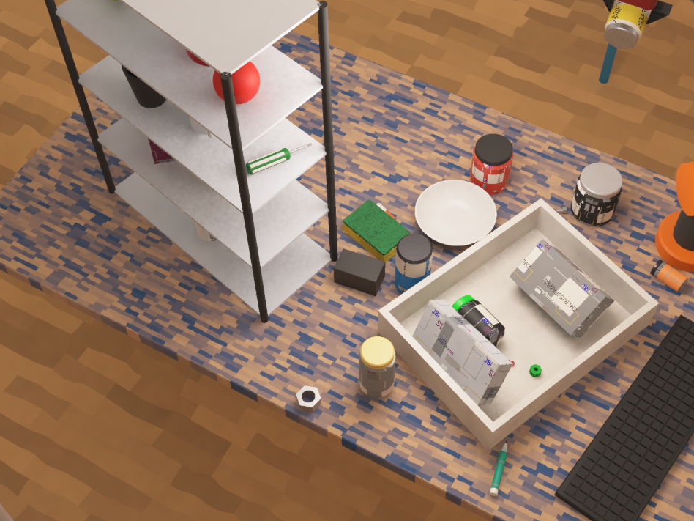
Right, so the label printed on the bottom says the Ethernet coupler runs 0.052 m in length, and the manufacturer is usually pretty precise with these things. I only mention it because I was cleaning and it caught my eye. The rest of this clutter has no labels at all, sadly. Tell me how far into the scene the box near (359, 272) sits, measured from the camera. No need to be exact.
About 1.9 m
